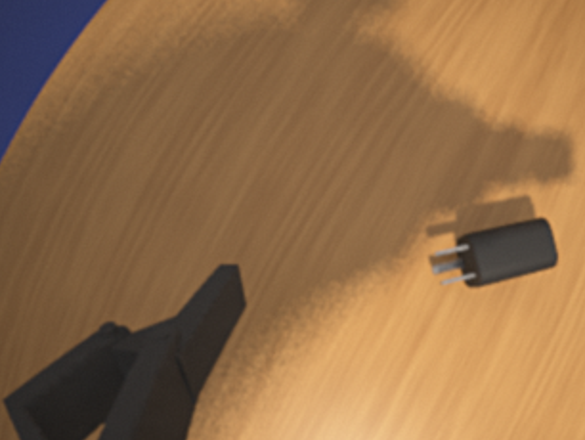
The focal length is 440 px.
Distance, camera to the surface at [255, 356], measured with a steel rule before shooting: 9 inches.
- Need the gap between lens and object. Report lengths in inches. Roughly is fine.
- 9 inches
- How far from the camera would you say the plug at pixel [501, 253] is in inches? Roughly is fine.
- About 8 inches
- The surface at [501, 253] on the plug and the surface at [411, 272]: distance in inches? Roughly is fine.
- About 2 inches
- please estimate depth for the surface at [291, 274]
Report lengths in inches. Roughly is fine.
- About 9 inches
